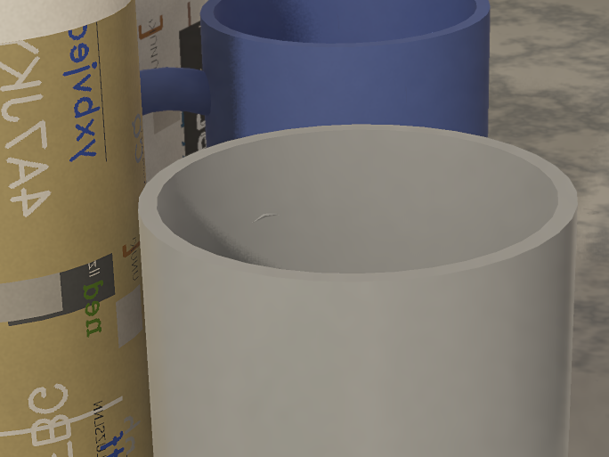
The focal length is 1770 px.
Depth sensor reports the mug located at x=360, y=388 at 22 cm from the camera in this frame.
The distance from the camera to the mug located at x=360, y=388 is 22 cm.
